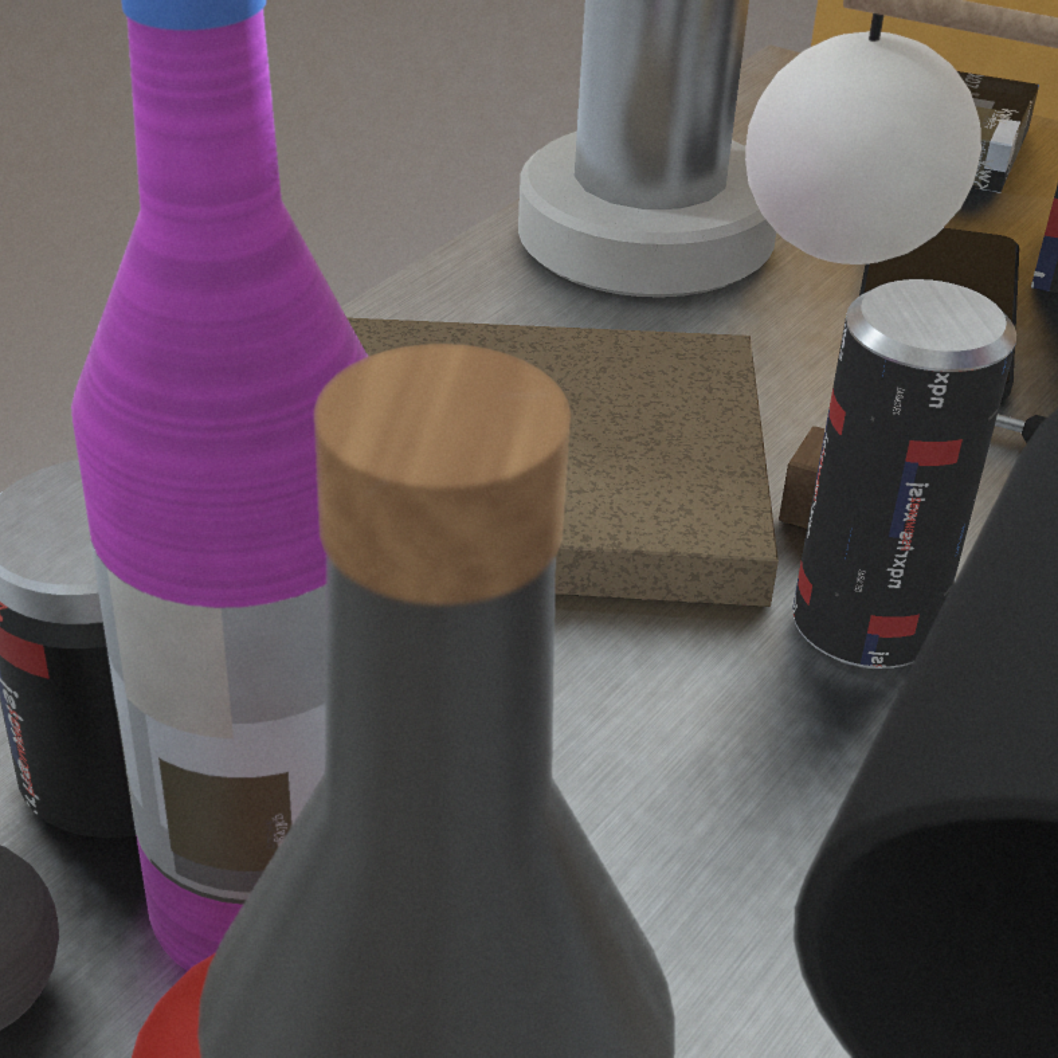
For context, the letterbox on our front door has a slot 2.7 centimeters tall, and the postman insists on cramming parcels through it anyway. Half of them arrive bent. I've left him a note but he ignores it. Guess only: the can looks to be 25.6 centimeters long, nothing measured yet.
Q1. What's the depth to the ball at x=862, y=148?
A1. About 39 centimeters

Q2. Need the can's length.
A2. About 13.9 centimeters

